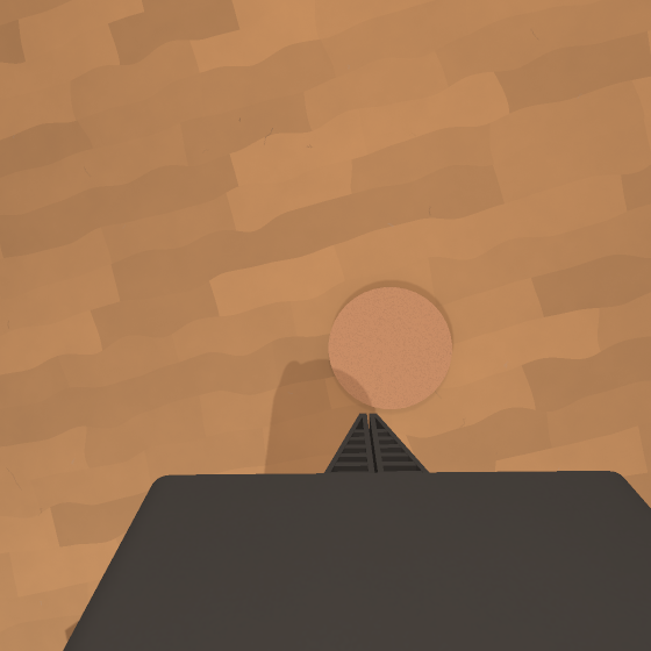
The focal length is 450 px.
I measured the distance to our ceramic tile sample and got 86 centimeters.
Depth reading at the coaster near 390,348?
35.8 centimeters
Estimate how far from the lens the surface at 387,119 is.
35.7 centimeters
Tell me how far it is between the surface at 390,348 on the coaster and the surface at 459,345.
5.5 centimeters
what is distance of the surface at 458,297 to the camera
35.5 centimeters
